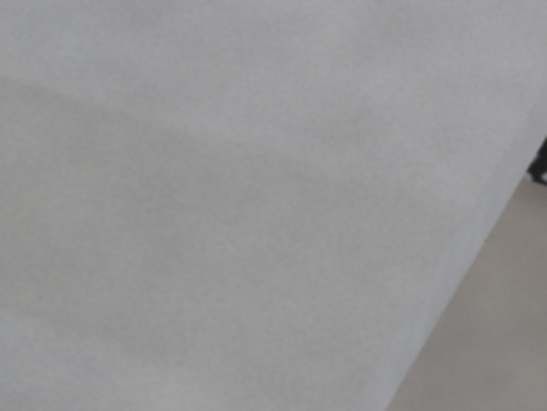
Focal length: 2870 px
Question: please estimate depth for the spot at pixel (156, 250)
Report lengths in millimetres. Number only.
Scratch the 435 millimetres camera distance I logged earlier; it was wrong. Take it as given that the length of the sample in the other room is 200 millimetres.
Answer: 420

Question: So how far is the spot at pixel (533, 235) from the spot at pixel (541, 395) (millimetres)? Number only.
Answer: 59

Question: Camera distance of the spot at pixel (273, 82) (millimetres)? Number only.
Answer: 446

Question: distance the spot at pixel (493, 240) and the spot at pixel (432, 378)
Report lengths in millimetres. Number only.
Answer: 55

